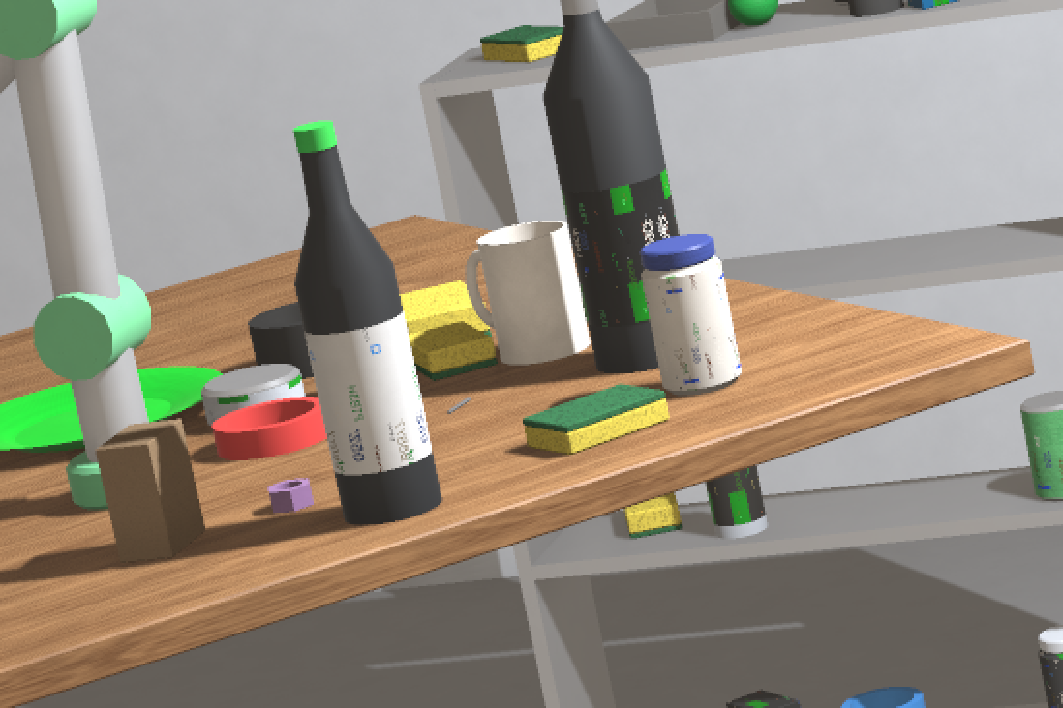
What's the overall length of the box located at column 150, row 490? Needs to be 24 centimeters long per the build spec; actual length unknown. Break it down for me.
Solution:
Depth ≈ 349.4 cm
Edge pixels: (136, 425), (165, 557)
Apparent size = sqrt((165 - 136)^2 + (557 - 425)^2) = 135 px
Focal length ≈ 4620 px
Real size = depth * apparent size / focal length = 349.4 * 135 / 4620 = 10.2 cm
